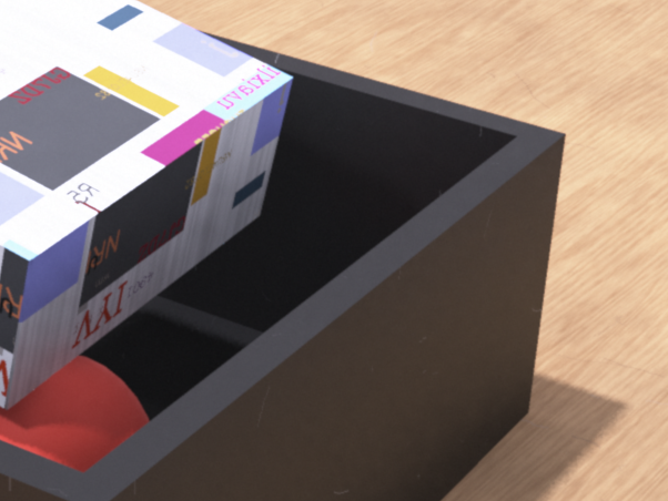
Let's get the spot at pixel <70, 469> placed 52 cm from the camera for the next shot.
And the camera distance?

About 58.7 cm.

